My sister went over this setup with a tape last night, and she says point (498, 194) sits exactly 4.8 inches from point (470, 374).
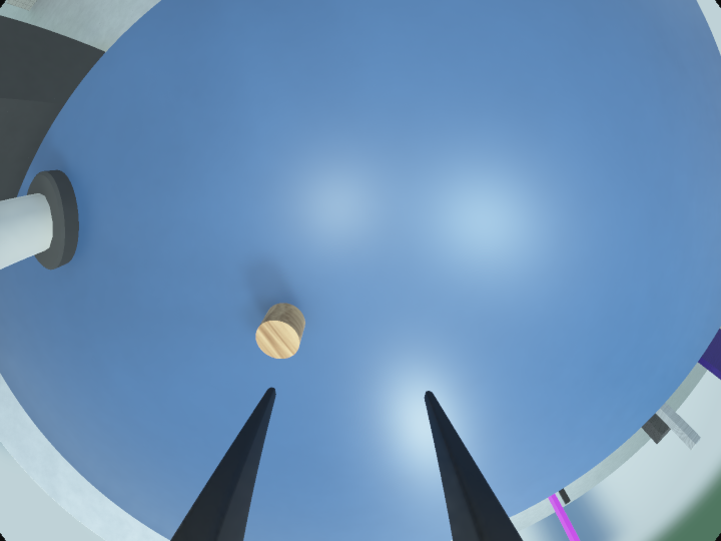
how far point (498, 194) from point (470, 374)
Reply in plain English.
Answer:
The Euclidean distance from point (498, 194) to point (470, 374) measures 4.8 inches.
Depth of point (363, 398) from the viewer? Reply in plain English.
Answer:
The camera sees point (363, 398) at a depth of 7 inches.
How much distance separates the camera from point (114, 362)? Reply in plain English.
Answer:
The depth of point (114, 362) is 6.6 inches.
